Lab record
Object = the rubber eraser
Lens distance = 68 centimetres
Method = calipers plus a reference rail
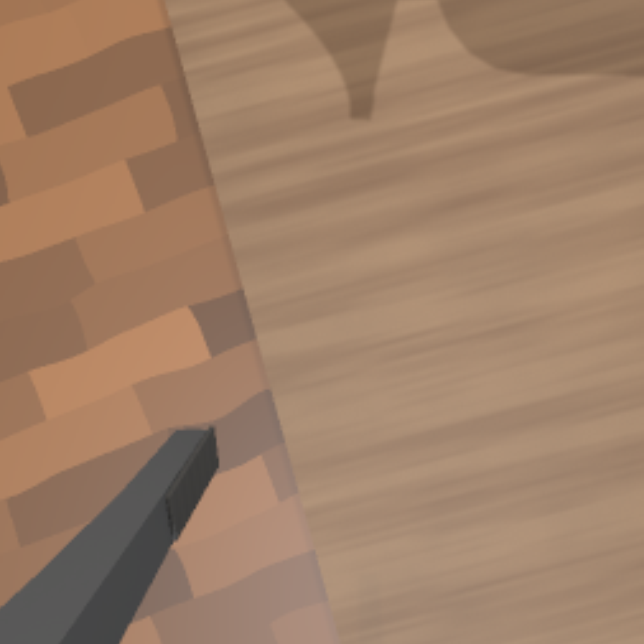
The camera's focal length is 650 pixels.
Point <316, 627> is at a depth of 25.5 centimetres.
